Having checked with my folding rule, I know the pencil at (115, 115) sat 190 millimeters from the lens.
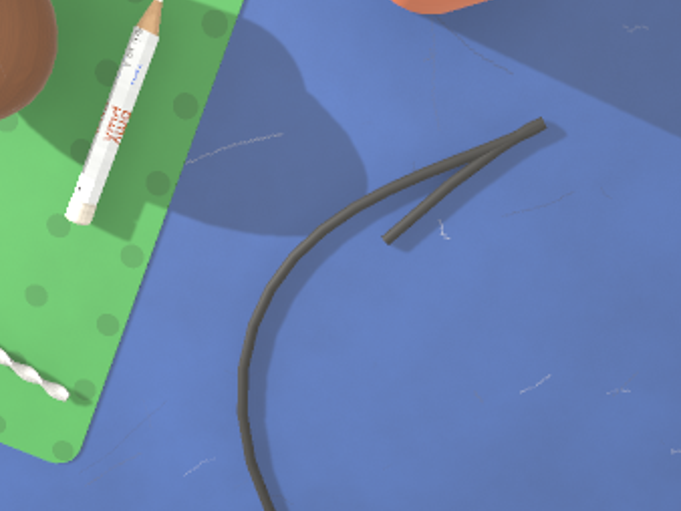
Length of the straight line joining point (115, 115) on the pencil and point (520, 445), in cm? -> approximately 17.3 cm
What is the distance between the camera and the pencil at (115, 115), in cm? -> 19 cm
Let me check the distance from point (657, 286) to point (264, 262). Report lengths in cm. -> approximately 12.8 cm
